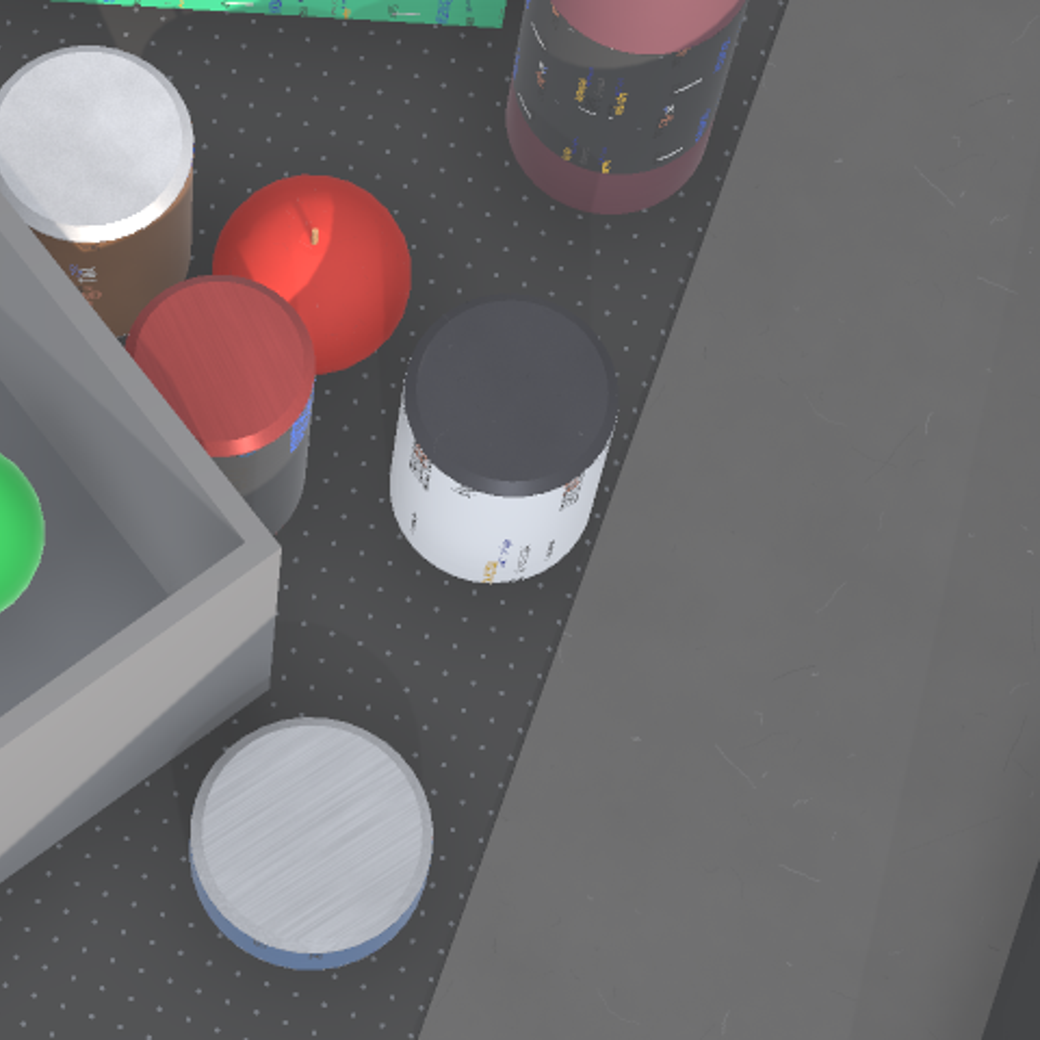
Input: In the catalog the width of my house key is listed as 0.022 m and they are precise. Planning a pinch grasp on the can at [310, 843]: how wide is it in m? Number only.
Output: 0.08
